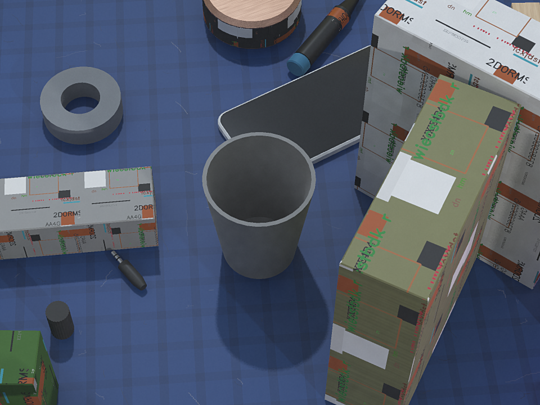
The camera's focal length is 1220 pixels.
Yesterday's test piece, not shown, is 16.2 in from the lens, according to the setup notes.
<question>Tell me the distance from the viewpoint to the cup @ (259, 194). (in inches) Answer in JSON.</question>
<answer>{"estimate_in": 36.6}</answer>
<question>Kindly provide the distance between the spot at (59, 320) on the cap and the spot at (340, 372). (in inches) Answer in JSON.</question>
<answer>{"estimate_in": 8.1}</answer>
